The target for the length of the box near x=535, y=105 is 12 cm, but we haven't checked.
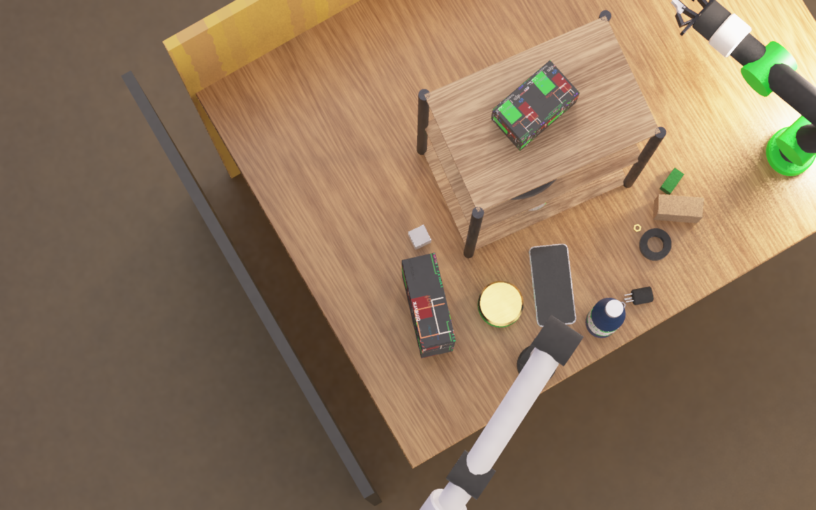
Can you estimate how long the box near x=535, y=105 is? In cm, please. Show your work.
Distance from the camera ≈ 310.8 cm
Opposite edges: (503, 132), (566, 78)
Span in pixels = √((566 − 503)² + (132 − 78)²) = 83 px
Focal length ≈ 1920 px
Actual span = distance from the camera × span in pixels / focal length = 310.8 × 83 / 1920 = 13.4 cm
